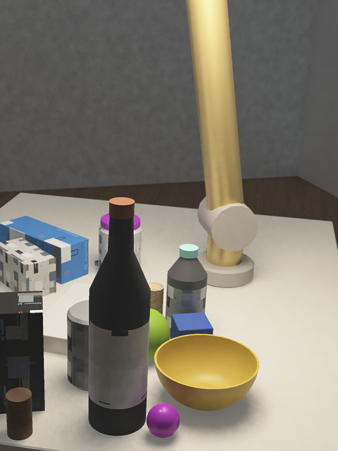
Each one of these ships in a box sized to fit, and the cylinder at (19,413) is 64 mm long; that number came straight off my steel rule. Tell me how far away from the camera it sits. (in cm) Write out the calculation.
Real size ≈ 6.4 cm (from the question)
Edges: (18, 387), (19, 440)
Size in the image = √((19 - 18)² + (440 - 387)²) = 53 px
Focal length ≈ 680 px
Distance from the camera = focal length · real size / size in the image = 680 · 6.4 / 53 = 82.1 cm
